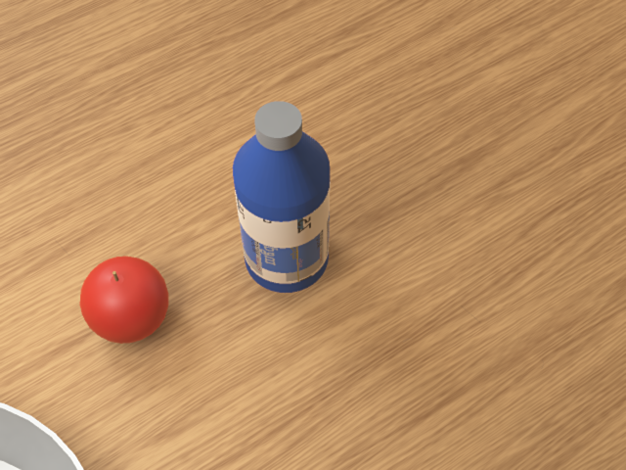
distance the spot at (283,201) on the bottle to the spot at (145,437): 7.7 in
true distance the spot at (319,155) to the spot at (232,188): 6.3 in
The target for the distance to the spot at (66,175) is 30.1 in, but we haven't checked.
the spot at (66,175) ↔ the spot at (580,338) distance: 17.1 in
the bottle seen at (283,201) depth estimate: 23.5 in
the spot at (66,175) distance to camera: 29.8 in
